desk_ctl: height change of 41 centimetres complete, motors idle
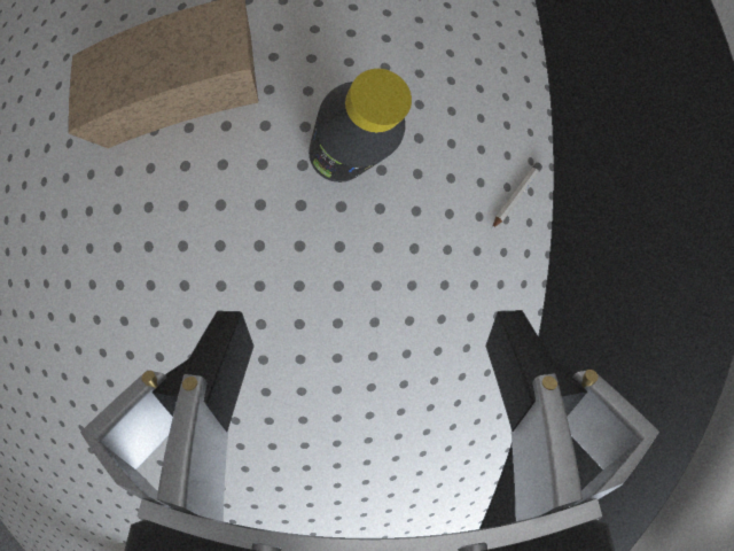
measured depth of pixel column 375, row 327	29 centimetres
